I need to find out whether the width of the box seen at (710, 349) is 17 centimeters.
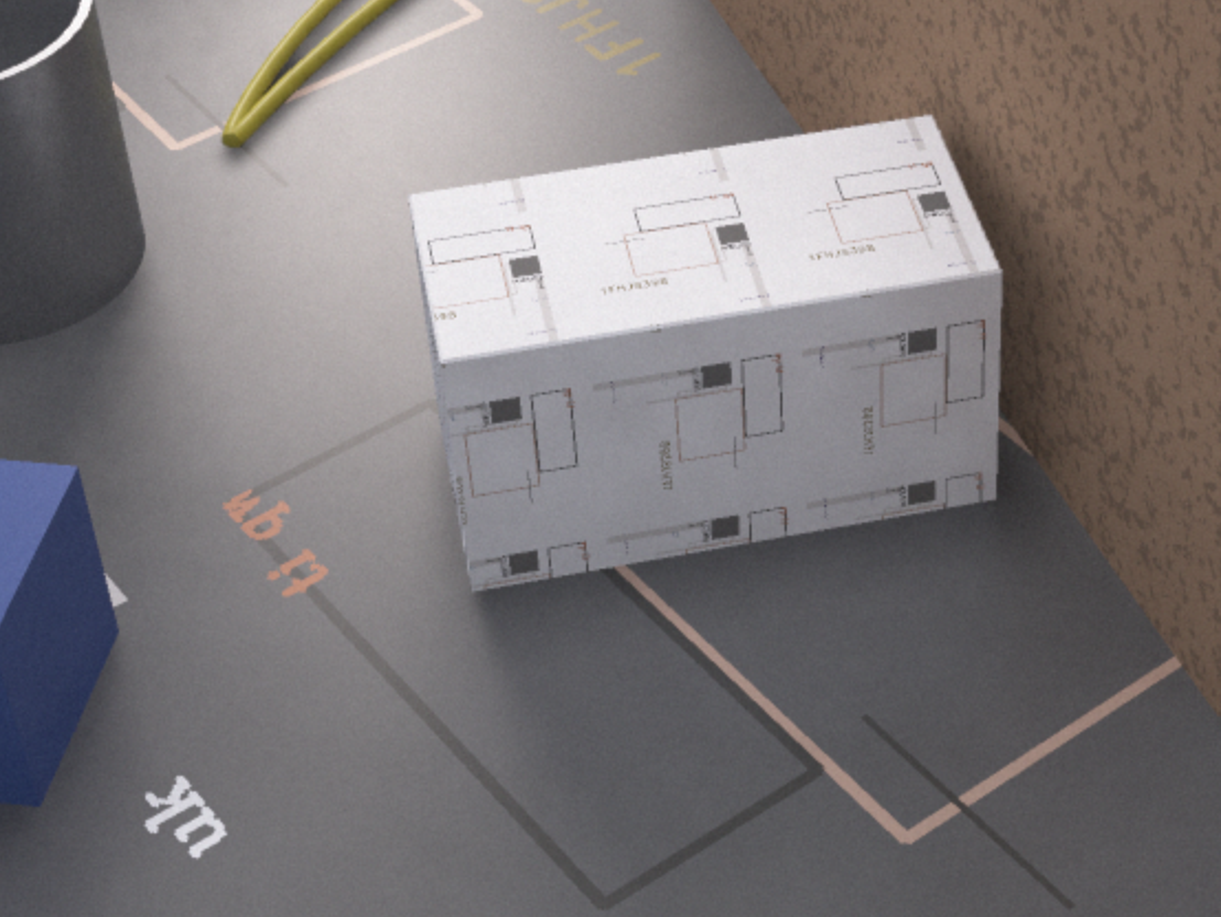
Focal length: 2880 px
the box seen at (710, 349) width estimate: 14.9 centimeters.
